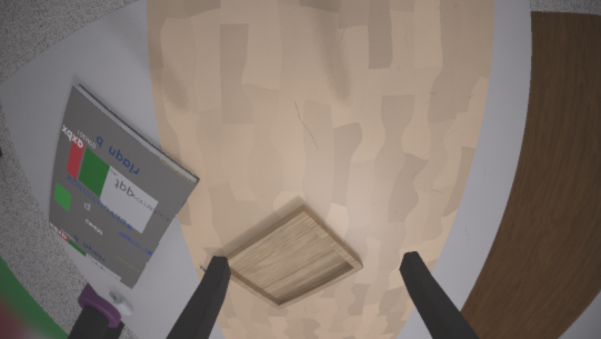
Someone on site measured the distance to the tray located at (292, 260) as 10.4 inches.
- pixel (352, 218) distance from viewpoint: 9.6 inches
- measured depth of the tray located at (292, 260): 10.4 inches
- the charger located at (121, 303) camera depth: 11.8 inches
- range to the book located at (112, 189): 8.3 inches
